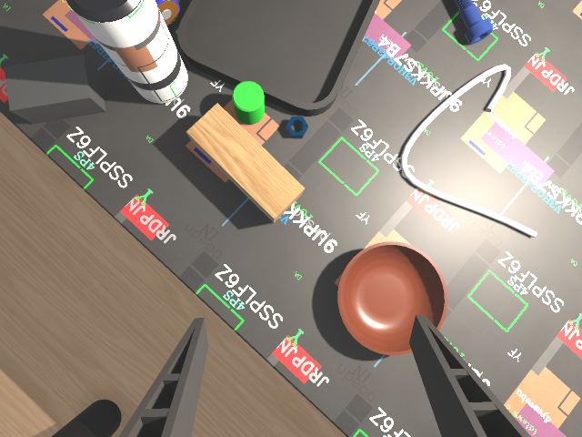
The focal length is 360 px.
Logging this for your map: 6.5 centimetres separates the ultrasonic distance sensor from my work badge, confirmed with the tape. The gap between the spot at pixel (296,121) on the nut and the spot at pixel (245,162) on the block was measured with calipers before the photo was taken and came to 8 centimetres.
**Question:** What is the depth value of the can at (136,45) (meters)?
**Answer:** 0.278 metres.

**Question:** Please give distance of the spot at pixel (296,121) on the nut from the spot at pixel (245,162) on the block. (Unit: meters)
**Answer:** You said it's 0.08 metres.

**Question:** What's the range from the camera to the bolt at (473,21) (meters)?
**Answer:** The depth is 0.389 metres.

